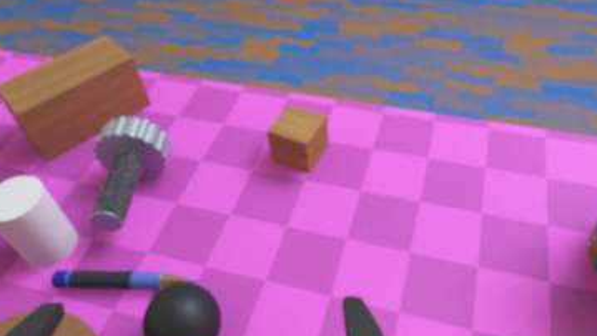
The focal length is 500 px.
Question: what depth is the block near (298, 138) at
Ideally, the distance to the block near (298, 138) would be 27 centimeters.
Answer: 33.4 centimeters

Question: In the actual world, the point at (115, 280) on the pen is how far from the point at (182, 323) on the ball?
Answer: 7.2 centimeters

